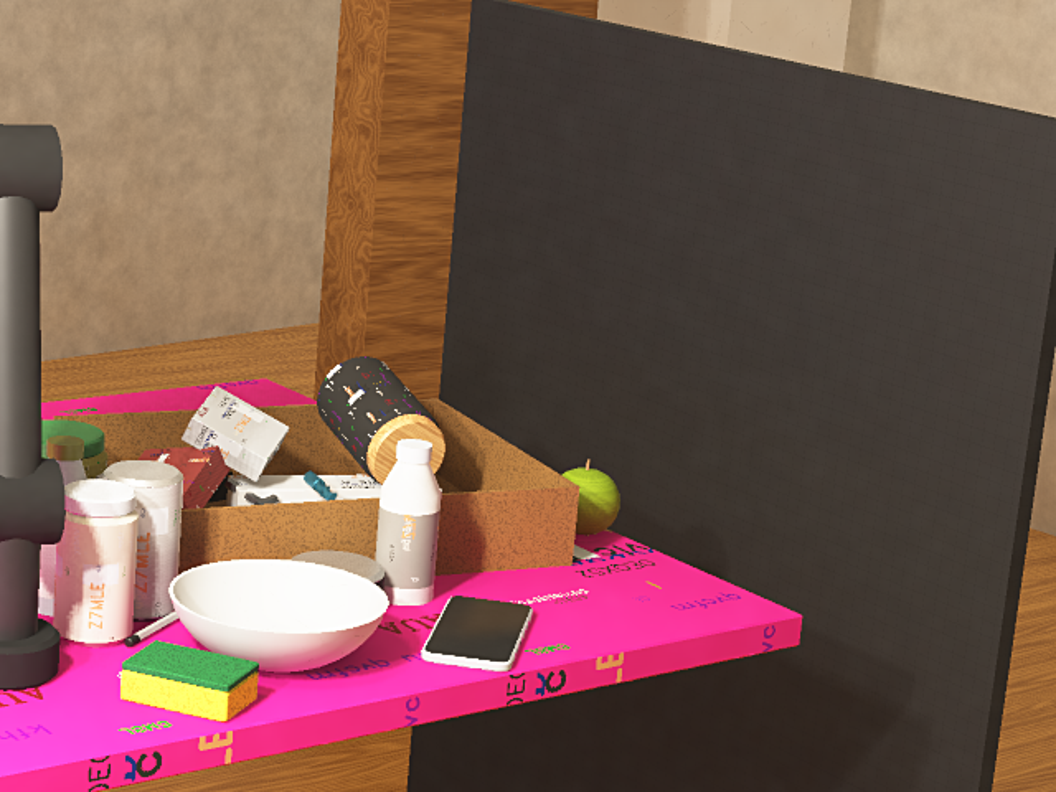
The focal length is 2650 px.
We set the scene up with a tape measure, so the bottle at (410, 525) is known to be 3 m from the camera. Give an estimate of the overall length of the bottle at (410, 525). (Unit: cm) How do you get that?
Depth = 300.0 cm (given)
Opposite edges: (401, 605), (415, 439)
Span in pixels = √((415 - 401)² + (605 - 439)²) = 167 px
True span = depth · span in pixels / focal length = 300.0 · 167 / 2650 = 18.9 cm
